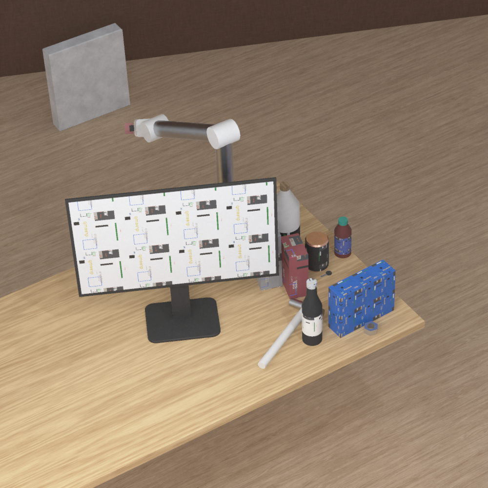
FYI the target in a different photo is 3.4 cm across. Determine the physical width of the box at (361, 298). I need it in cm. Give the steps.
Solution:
Depth ≈ 450.0 cm
Endpoints: (328, 315), (395, 282)
Size in pixels = √((395 − 328)² + (315 − 282)²) = 75 px
Focal length ≈ 1510 px
Actual size = depth × size in pixels / focal length = 450.0 × 75 / 1510 = 22.4 cm
